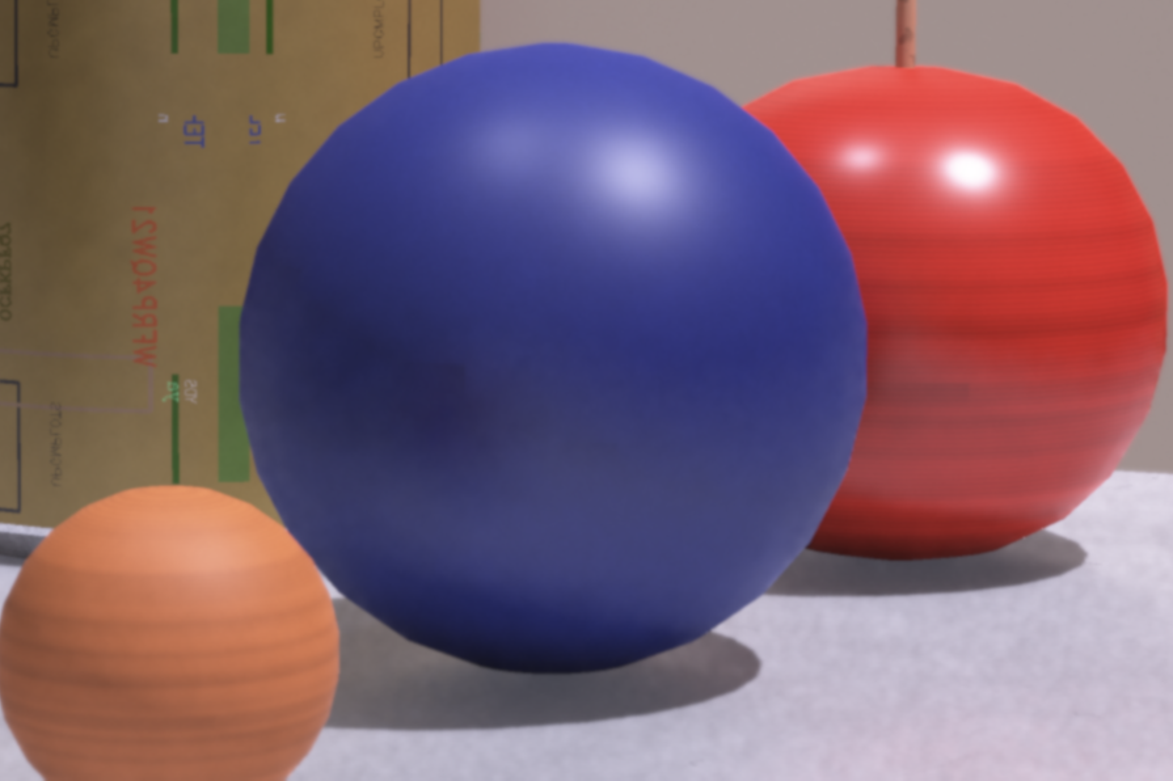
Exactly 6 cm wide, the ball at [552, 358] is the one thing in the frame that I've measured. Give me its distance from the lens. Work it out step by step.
True size ≈ 6.0 cm (your figure)
Endpoints: (240, 358), (865, 358)
Size in the image = 865 - 240 = 625 px
Focal length ≈ 3650 px
Distance = focal length × true size / size in the image = 3650 × 6.0 / 625 = 35.0 cm
